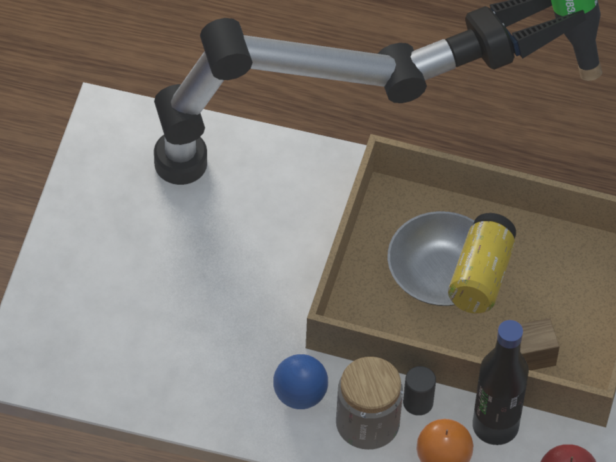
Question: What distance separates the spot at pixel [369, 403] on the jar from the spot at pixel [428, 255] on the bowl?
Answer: 31cm.

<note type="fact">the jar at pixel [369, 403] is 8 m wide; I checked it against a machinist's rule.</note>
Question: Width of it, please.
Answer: 8 m can't be right. It looks like about 8cm.

